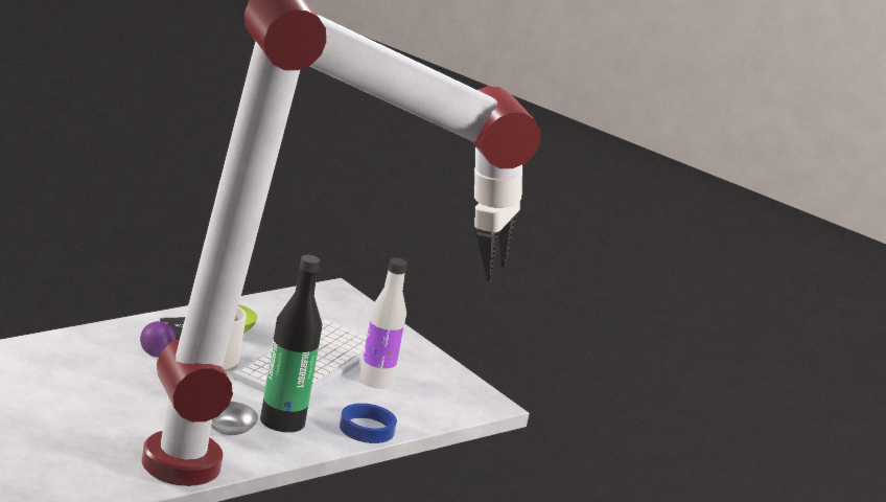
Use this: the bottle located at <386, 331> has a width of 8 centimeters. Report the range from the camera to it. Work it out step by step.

Real span = 8.0 cm, as given
Edge pixels: (369, 320), (403, 326)
Span in the image = √((403 − 369)² + (326 − 320)²) = 35 px
Focal length ≈ 2480 px
Depth = focal length × real span / span in the image = 2480 × 8.0 / 35 = 566.9 cm
